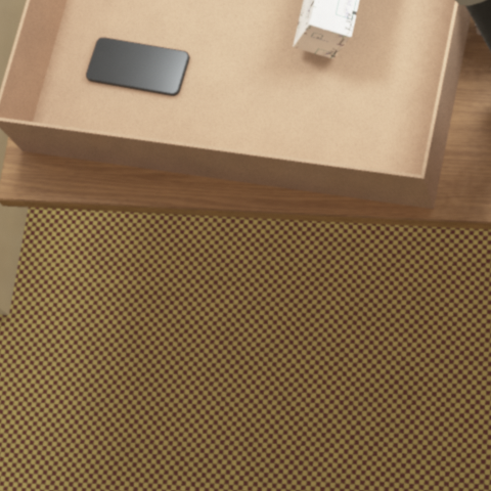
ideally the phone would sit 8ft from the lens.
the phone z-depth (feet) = 7
